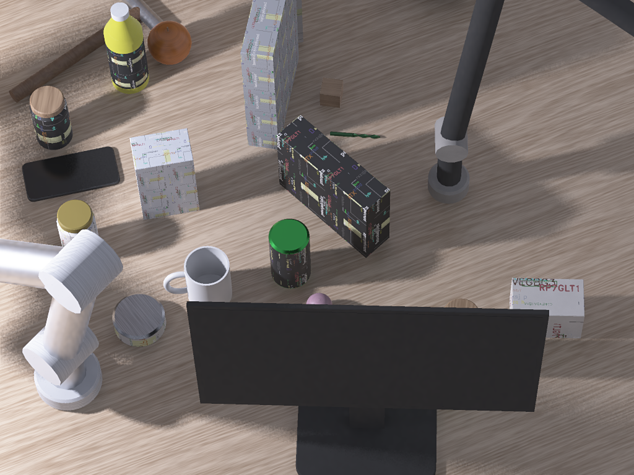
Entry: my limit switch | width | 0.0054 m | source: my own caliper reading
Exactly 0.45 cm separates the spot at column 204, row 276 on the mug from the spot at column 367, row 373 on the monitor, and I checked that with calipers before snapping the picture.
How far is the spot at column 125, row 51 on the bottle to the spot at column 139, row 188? Approximately 0.26 m.
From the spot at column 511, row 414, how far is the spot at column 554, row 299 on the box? Approximately 0.2 m.
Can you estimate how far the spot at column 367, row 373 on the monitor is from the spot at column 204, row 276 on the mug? I think there's been a mix-up: it looks like 0.45 m, not 0.45 cm.
